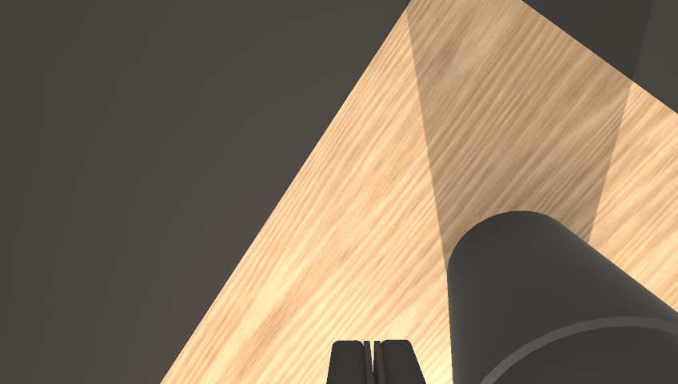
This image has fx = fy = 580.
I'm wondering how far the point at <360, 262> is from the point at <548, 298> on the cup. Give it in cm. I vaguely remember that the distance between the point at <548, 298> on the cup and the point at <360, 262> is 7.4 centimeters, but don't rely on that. 9.7
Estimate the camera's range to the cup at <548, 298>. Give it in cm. 16.4
